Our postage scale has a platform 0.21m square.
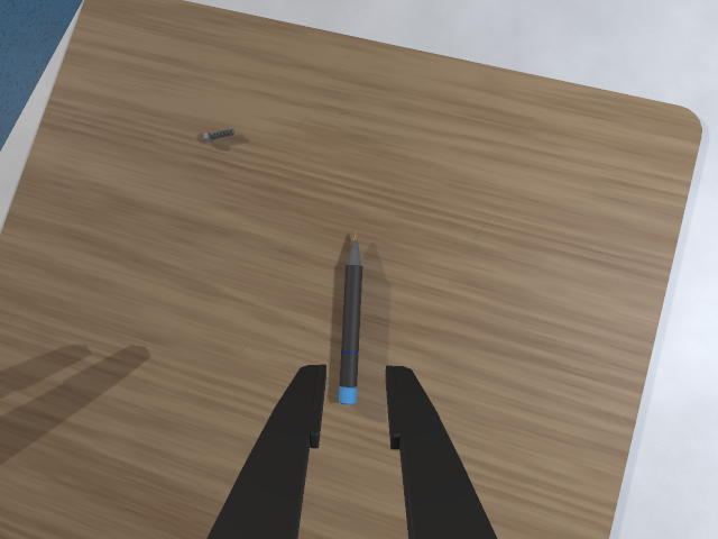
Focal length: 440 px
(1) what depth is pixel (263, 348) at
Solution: Pixel (263, 348) has a depth from the camera of 0.268m.
